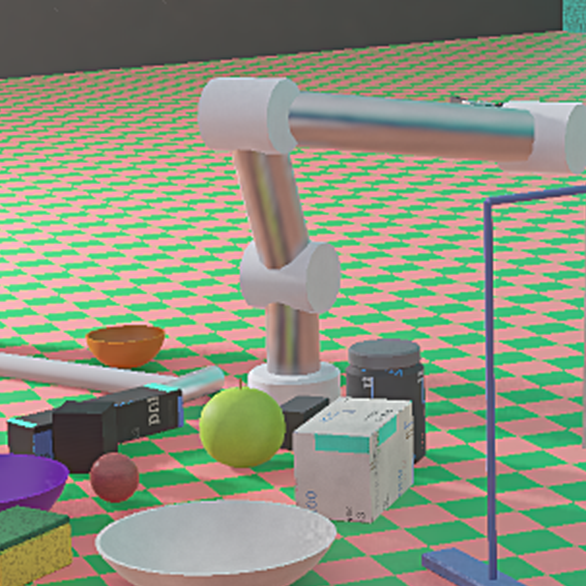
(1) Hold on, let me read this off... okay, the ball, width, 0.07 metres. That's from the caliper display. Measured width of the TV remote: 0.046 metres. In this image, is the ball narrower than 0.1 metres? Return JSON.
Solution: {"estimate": true}
